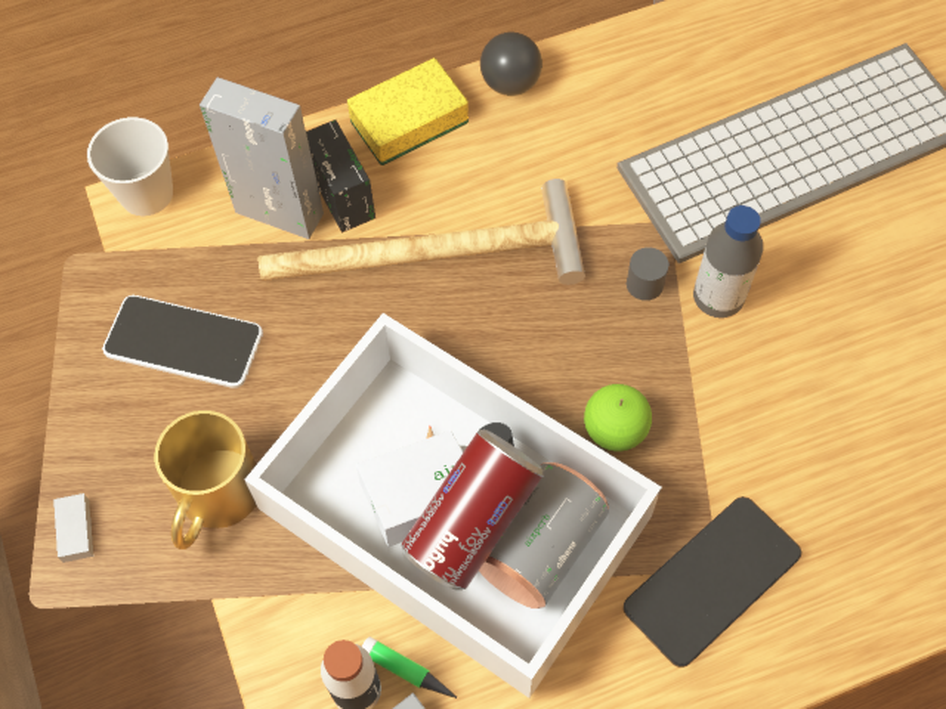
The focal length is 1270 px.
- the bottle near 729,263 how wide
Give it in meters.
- Around 0.05 m
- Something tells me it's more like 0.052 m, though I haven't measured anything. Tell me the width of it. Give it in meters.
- Around 0.05 m
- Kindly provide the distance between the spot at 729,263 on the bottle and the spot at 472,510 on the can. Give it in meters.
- Around 0.344 m
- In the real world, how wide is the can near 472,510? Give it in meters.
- Around 0.064 m
